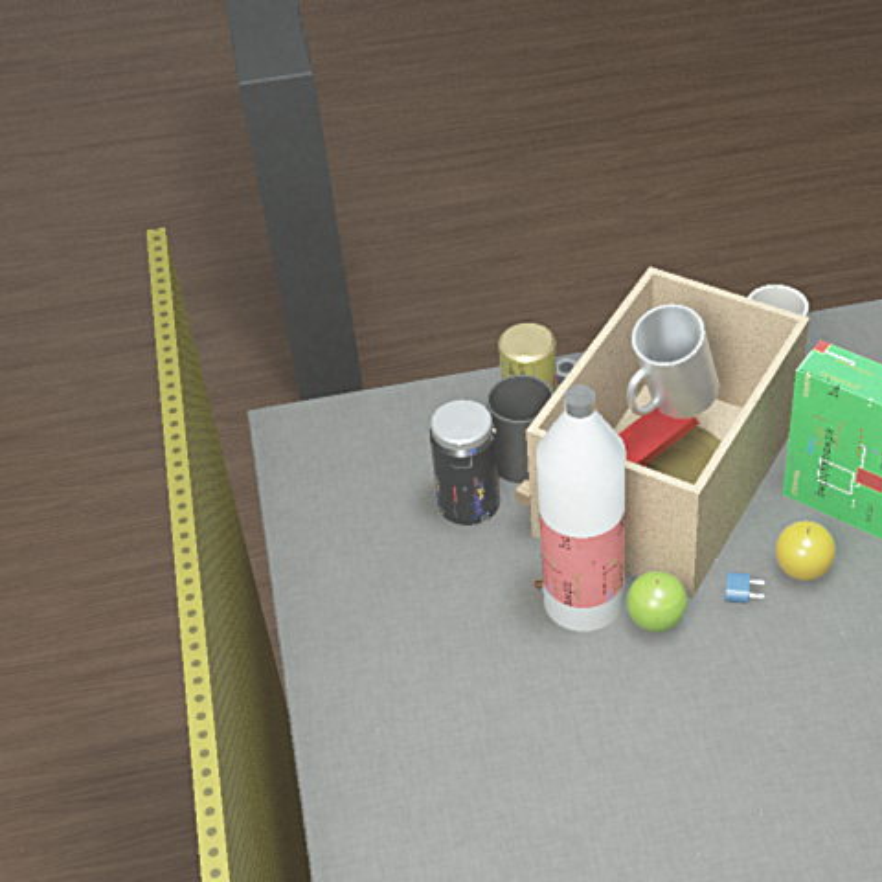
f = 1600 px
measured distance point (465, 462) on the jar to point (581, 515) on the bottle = 0.21 metres
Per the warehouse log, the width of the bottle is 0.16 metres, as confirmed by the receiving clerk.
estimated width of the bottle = 0.16 metres
